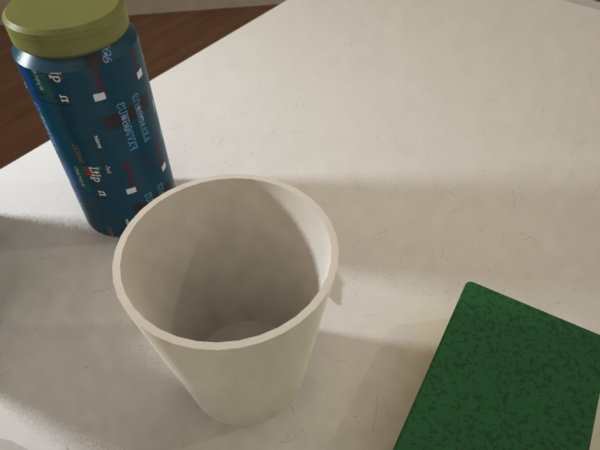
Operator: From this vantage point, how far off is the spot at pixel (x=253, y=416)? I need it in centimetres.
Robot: The camera sees the spot at pixel (x=253, y=416) at a depth of 25.2 cm.
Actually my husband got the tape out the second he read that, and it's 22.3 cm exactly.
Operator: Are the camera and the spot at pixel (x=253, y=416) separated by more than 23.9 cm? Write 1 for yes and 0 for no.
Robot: 0
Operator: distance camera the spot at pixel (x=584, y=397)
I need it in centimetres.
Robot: Measured from the camera, the spot at pixel (x=584, y=397) is 21 cm away.
